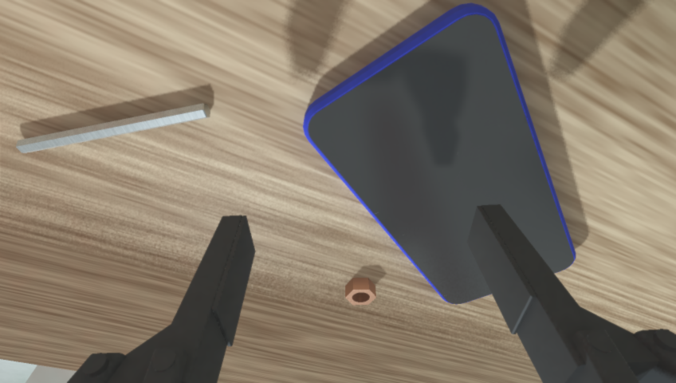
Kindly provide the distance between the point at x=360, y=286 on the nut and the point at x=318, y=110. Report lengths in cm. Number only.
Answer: 11.3
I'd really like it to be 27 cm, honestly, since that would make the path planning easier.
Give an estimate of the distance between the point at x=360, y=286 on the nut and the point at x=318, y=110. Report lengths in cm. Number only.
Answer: 11.3
